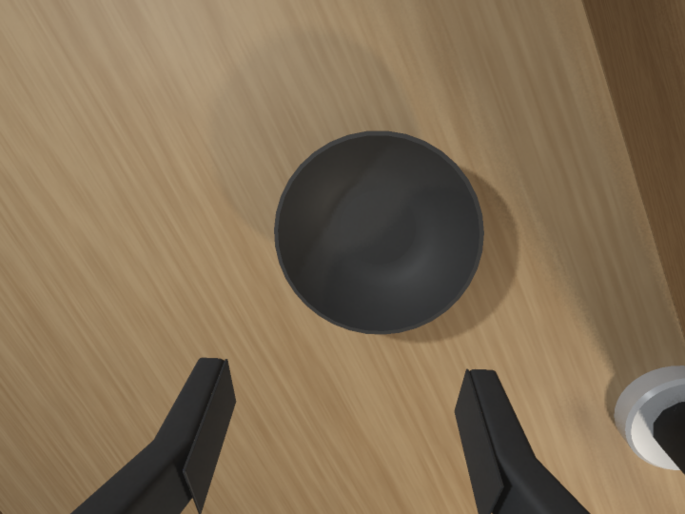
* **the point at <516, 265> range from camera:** 314 mm
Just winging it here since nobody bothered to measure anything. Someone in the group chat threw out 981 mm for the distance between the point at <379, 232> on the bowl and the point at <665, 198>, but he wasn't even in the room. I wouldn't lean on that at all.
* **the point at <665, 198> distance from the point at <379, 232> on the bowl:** 1049 mm
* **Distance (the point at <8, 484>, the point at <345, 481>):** 416 mm
